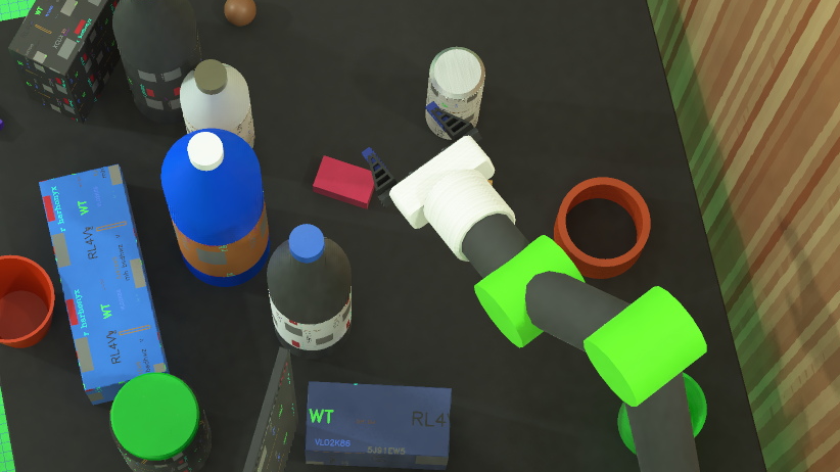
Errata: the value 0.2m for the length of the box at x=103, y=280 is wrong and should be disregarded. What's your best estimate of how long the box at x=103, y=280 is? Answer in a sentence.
I'd say 0.21m.
